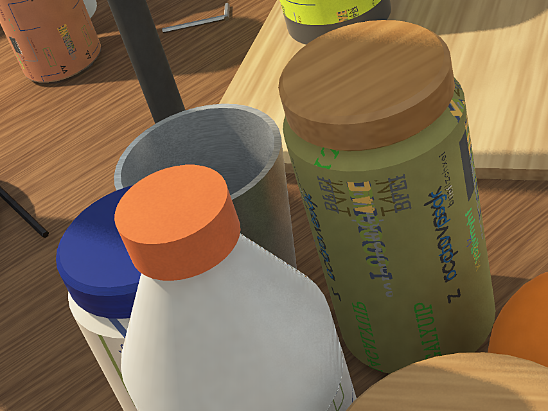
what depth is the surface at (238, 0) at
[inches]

The surface at (238, 0) is at a depth of 27.3 inches.

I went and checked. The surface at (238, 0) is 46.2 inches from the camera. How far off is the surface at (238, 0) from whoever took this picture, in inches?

The surface at (238, 0) is at a depth of 46.2 inches.

